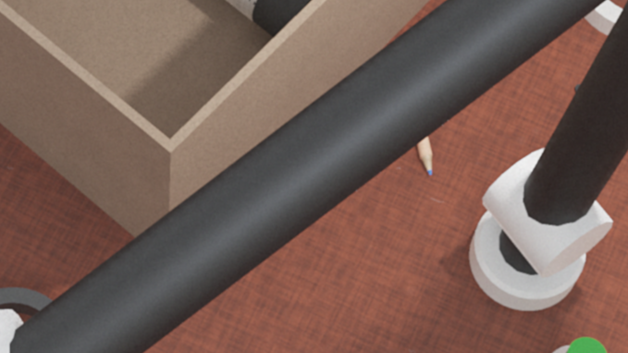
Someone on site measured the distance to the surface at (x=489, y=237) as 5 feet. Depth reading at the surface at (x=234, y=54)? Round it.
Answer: 5 feet
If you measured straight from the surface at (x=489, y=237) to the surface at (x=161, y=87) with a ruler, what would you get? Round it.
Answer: 1 foot
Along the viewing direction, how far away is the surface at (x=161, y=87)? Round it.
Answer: 5 feet
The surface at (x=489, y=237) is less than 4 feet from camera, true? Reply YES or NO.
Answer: NO
